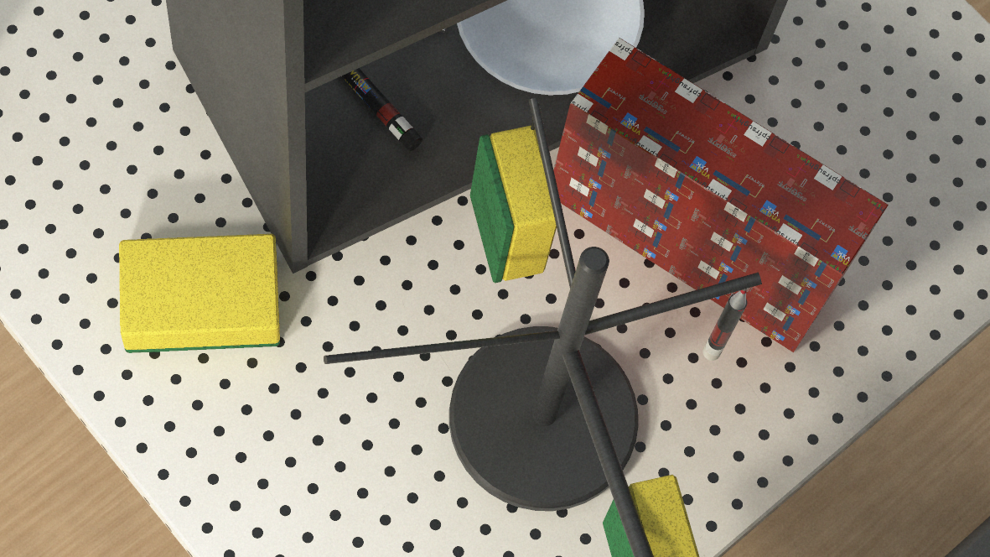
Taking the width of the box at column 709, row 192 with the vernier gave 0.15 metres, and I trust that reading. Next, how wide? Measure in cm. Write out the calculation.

True size ≈ 15.0 cm, as given
Answer: 15.0 cm
